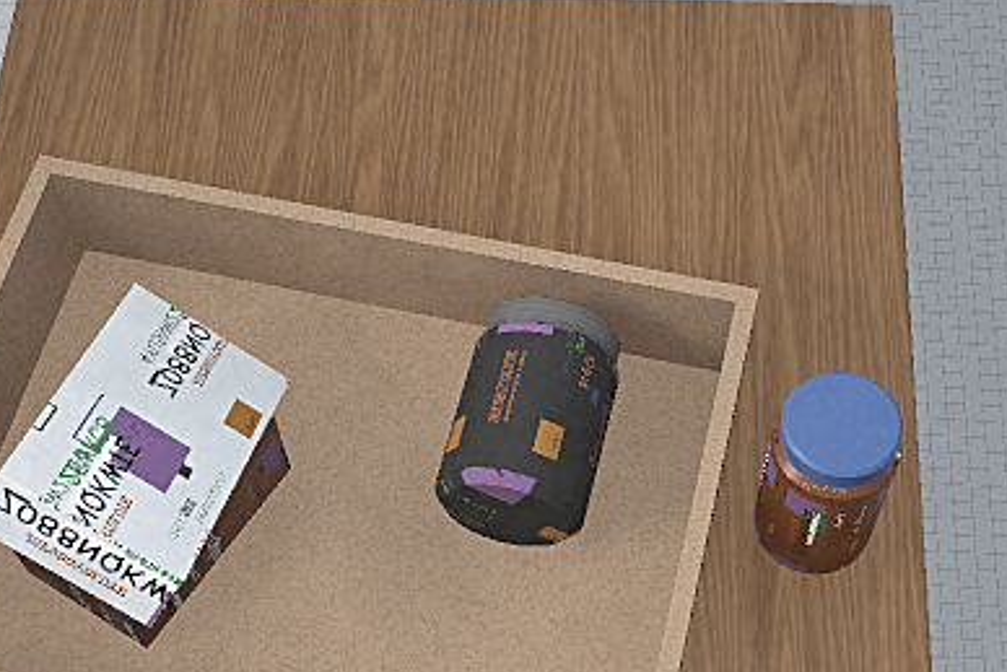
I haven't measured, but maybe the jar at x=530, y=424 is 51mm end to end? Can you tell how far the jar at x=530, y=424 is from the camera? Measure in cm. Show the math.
Physical size ≈ 12.9 cm
Edges: (500, 541), (560, 300)
Size in pixels = √((560 - 500)² + (541 - 300)²) = 248 px
Focal length ≈ 1660 px
Depth = focal length · physical size / size in pixels = 1660 · 12.9 / 248 = 86.3 cm
